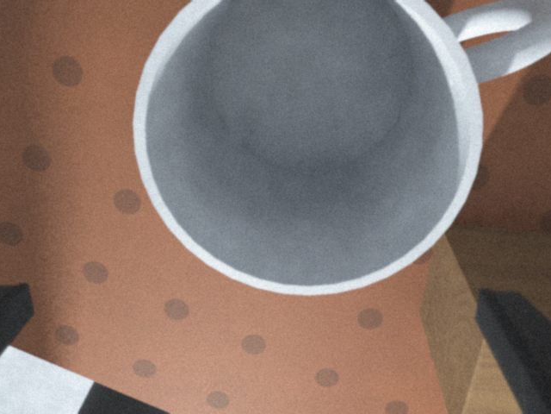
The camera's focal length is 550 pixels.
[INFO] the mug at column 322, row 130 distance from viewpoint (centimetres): 24
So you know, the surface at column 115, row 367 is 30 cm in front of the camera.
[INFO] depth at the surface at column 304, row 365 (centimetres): 29
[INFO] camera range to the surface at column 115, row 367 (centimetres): 30
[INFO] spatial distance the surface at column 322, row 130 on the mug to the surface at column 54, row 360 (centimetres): 19
